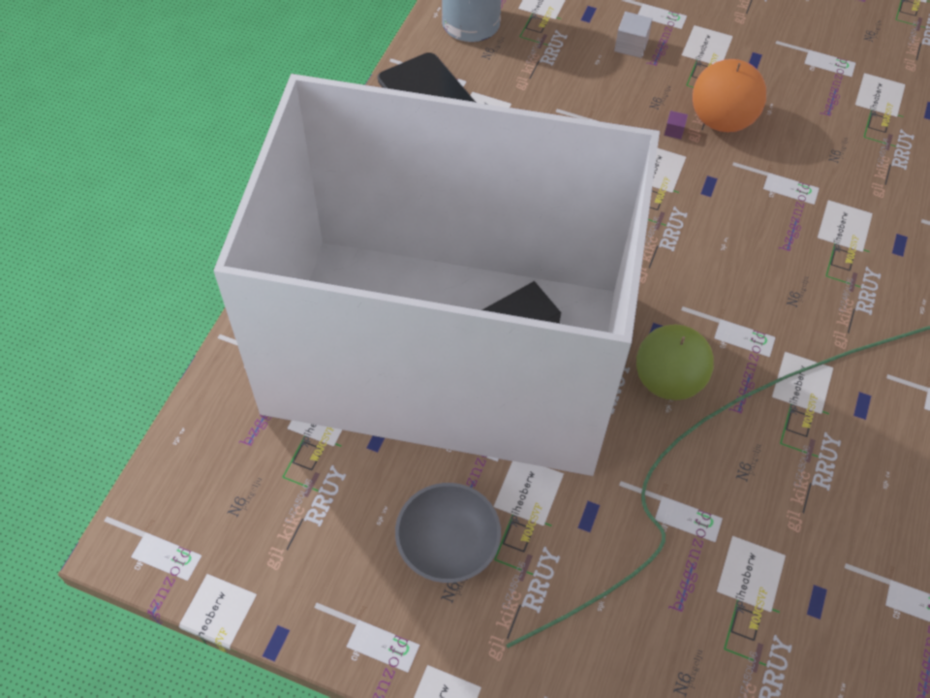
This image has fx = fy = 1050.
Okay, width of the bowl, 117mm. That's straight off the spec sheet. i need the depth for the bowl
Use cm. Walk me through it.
Real size = 11.7 cm, as given
Edges: (395, 532), (500, 532)
Apparent size = 500 − 395 = 105 px
Depth = focal length × real size / apparent size = 1050 × 11.7 / 105 = 117.0 cm
